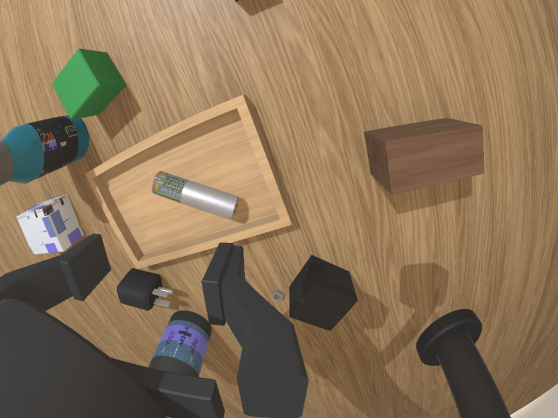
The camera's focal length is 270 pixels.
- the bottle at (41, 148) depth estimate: 13.6 cm
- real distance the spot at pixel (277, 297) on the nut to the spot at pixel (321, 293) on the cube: 6.4 cm
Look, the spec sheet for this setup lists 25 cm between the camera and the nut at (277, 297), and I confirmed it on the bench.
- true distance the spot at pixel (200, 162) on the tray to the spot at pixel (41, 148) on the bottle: 12.7 cm
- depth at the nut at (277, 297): 25 cm
